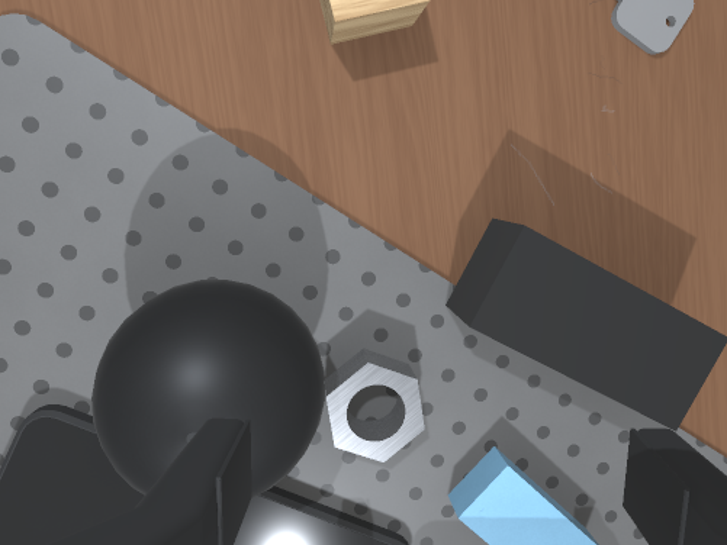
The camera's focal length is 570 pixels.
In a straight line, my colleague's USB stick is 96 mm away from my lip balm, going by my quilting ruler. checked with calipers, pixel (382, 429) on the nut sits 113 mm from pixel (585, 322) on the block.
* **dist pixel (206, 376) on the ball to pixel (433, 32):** 194 mm
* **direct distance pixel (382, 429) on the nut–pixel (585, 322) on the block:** 113 mm
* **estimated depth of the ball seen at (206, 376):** 202 mm
